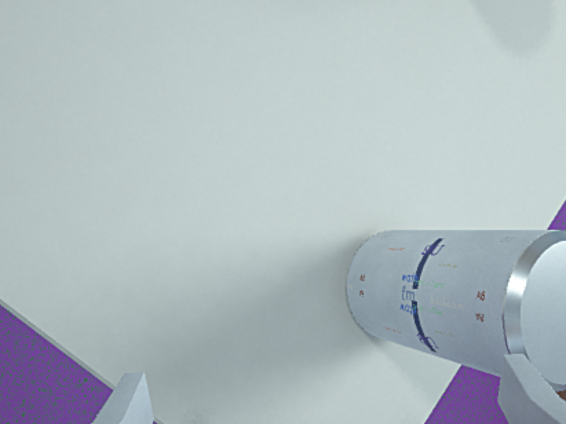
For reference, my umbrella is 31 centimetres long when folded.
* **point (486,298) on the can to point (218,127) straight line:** 15.5 centimetres
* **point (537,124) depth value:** 36.9 centimetres
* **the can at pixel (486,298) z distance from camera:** 19.6 centimetres
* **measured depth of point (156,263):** 25.1 centimetres
